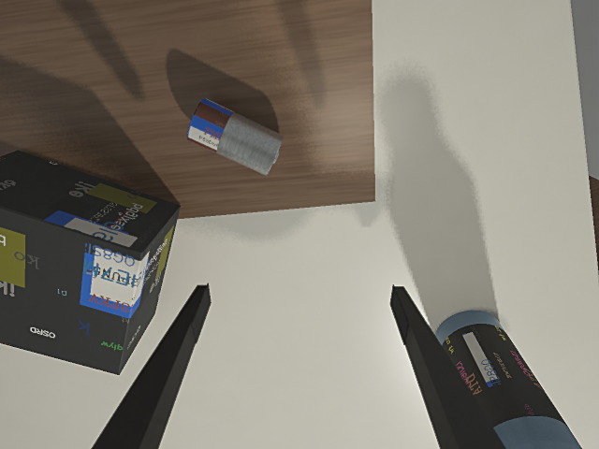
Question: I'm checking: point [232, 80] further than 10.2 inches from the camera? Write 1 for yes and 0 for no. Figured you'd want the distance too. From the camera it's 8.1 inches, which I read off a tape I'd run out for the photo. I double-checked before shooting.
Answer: 0

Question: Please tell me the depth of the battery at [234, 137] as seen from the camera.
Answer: Roughly 7.7 inches

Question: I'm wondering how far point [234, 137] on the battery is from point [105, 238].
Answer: Roughly 3.5 inches

